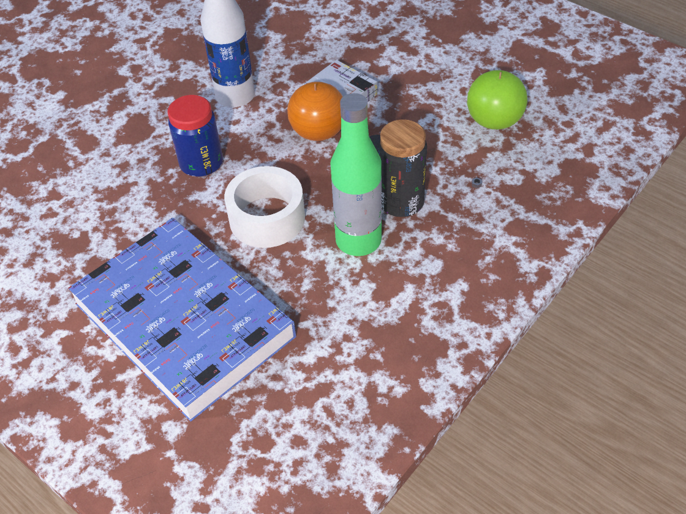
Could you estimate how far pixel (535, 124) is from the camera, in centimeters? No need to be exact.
Approximately 126 cm
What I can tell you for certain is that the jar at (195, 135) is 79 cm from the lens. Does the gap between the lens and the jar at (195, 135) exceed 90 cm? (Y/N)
N
